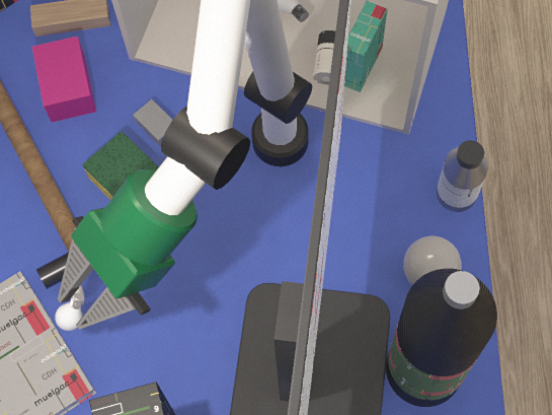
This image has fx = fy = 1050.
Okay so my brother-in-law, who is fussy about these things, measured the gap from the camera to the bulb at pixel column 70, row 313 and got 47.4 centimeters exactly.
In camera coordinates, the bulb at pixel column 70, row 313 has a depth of 47.4 centimeters.
